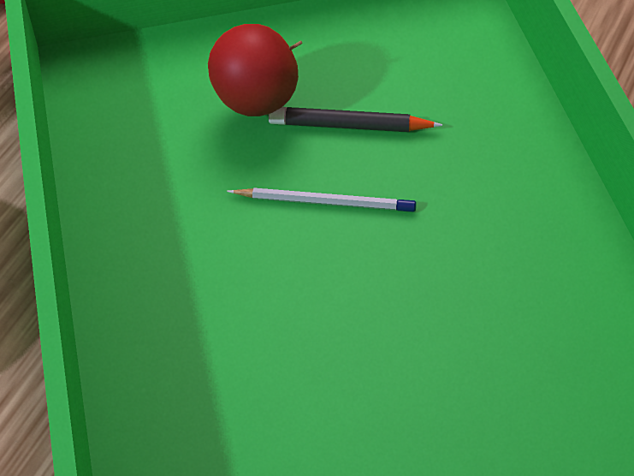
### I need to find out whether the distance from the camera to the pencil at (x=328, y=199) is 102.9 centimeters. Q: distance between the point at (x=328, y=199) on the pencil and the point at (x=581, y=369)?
21.5 centimeters

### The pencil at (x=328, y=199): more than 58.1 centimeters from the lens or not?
yes

